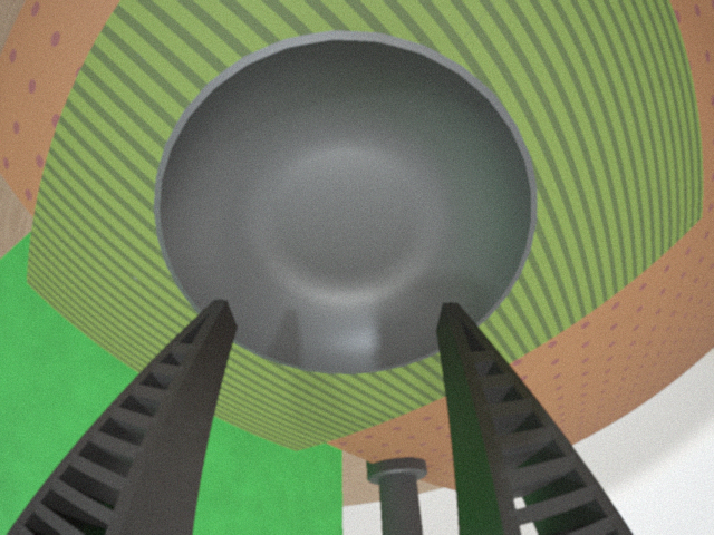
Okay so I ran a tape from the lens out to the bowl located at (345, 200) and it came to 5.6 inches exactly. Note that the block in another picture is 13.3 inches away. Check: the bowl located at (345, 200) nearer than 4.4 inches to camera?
no
